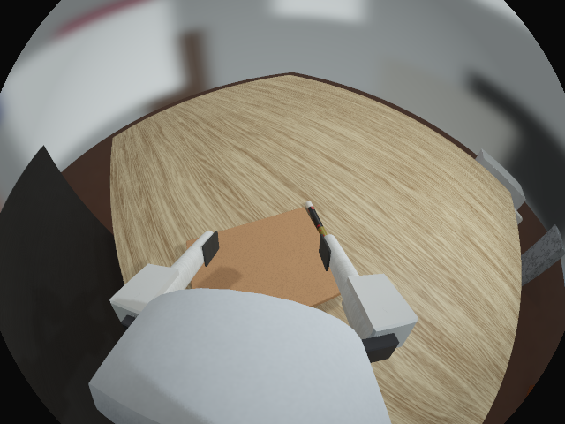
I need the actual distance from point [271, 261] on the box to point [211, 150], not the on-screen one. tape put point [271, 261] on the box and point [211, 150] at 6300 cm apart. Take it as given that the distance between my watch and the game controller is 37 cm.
Roughly 32.2 cm. The 6300 cm figure must have the wrong number or unit.
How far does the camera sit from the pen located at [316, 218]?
28 cm
